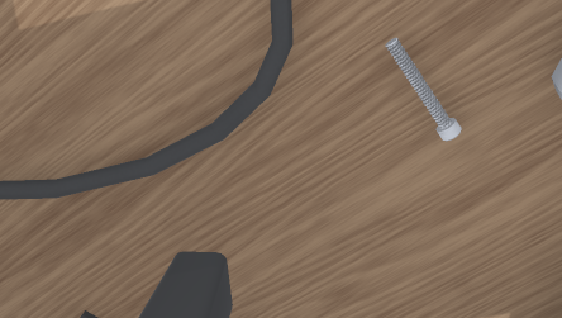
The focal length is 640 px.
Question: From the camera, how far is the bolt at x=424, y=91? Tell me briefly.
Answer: The bolt at x=424, y=91 sits about 16.9 cm away.

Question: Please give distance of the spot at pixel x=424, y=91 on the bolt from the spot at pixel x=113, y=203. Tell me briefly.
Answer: ~10.2 cm

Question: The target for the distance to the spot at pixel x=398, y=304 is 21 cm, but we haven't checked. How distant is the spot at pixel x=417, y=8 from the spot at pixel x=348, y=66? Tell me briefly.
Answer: ~2.5 cm

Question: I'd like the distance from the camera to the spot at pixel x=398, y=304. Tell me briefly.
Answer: 20.9 cm or so.

